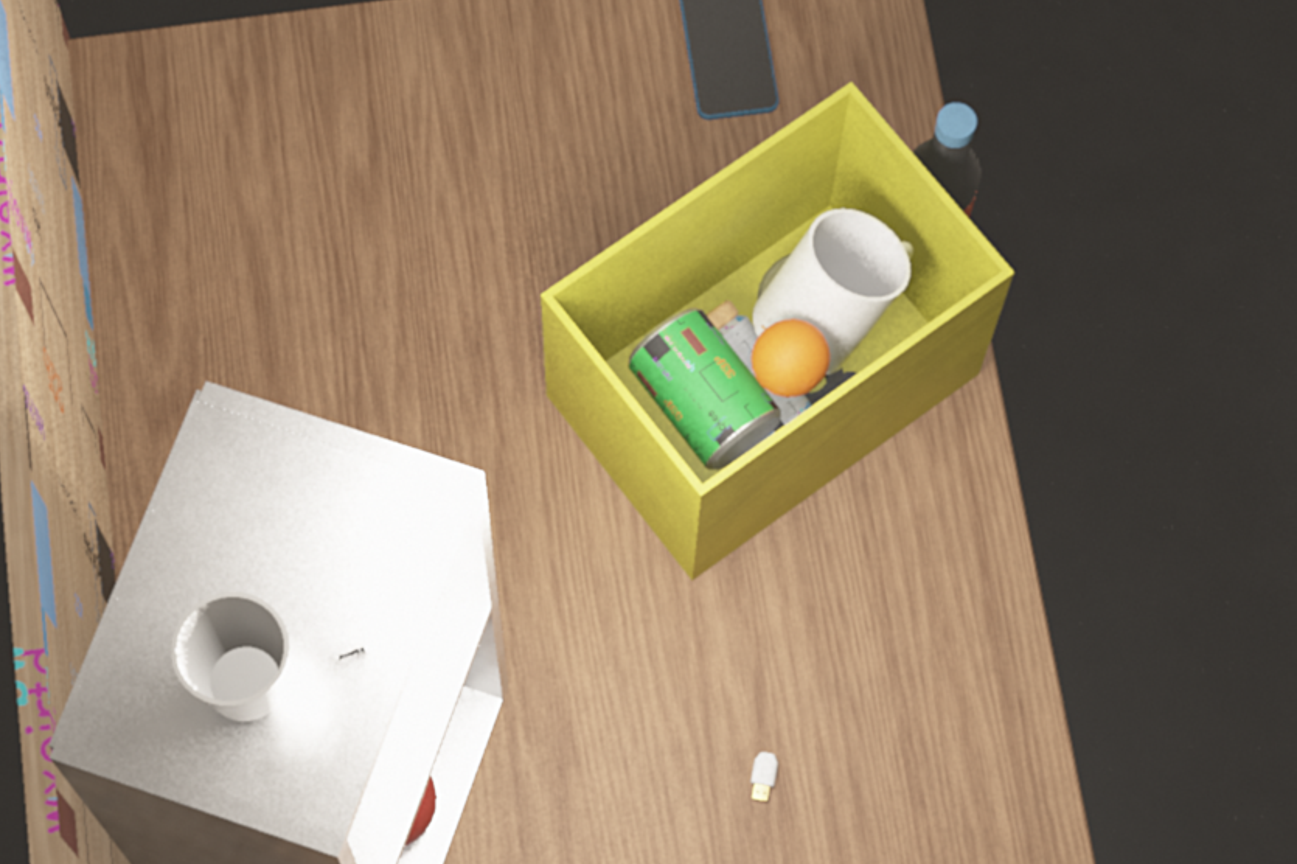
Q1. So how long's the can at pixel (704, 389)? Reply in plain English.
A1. The longest visible dimension of the can at pixel (704, 389) is 0.12 metres.

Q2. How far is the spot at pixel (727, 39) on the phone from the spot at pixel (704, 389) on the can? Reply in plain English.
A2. In the real scene, the spot at pixel (727, 39) on the phone and the spot at pixel (704, 389) on the can are separated by 0.41 metres, point to point.

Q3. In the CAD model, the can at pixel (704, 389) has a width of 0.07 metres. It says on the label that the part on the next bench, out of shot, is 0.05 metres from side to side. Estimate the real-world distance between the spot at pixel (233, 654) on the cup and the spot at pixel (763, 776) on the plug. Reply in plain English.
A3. The segment joining the spot at pixel (233, 654) on the cup and the spot at pixel (763, 776) on the plug has a length of 0.61 metres.

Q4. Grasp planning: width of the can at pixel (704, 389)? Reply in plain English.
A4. The span of the can at pixel (704, 389) from edge to edge is 0.07 metres.

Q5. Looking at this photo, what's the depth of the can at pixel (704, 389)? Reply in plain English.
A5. Relative to the camera, the can at pixel (704, 389) sits at a depth of 2.16 metres.

